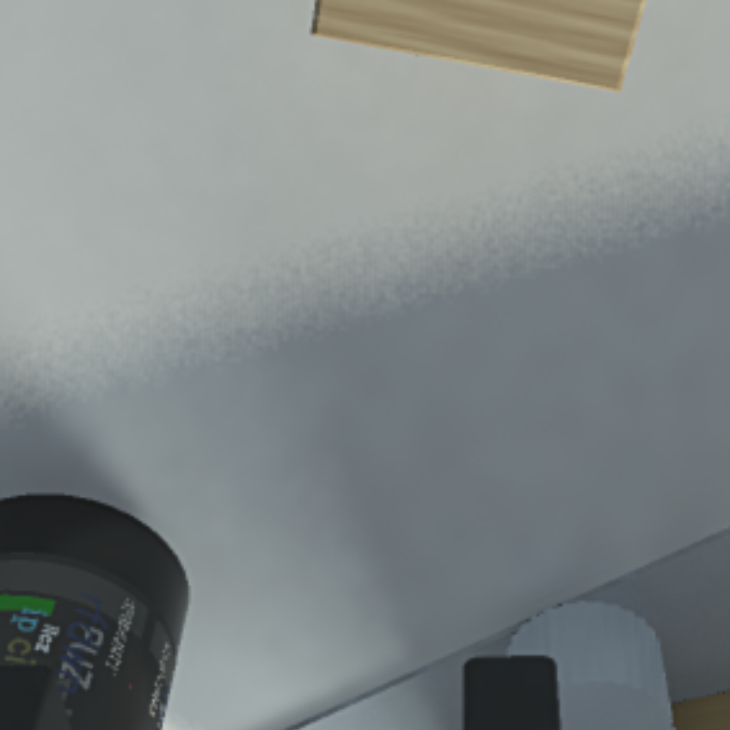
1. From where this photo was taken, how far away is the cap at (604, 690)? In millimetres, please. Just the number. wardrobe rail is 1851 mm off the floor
244
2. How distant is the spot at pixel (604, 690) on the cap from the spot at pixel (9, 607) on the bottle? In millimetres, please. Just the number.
105
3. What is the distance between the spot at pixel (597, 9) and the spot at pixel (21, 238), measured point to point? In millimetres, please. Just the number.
108
